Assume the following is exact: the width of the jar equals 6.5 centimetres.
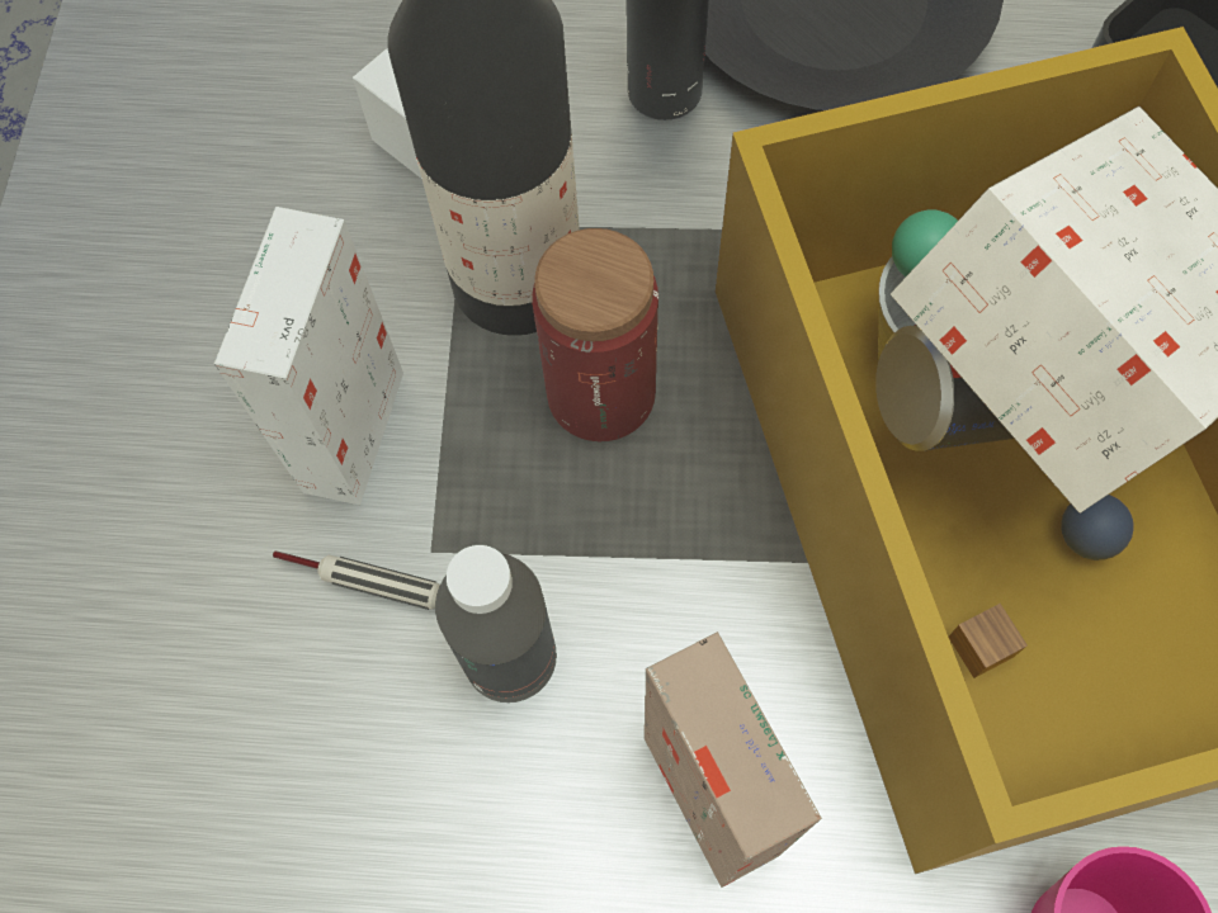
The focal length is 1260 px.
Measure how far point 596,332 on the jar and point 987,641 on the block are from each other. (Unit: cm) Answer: Approximately 28.2 centimetres
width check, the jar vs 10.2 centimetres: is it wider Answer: No
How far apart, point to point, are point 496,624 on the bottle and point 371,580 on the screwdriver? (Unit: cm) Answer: Approximately 15.9 centimetres
